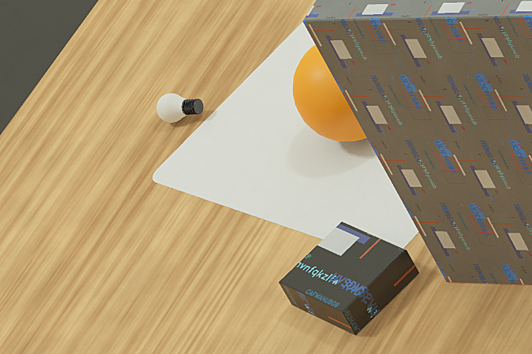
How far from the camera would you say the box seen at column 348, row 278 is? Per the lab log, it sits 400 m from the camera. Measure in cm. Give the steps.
400 m can't be right, so I'll go by the picture.
Physical size ≈ 7.0 cm
Edges: (311, 314), (386, 241)
Apparent size = sqrt((386 - 311)^2 + (314 - 241)^2) = 105 px
Focal length ≈ 3460 px
Distance from the camera = focal length * physical size / apparent size = 3460 * 7.0 / 105 = 230.7 cm
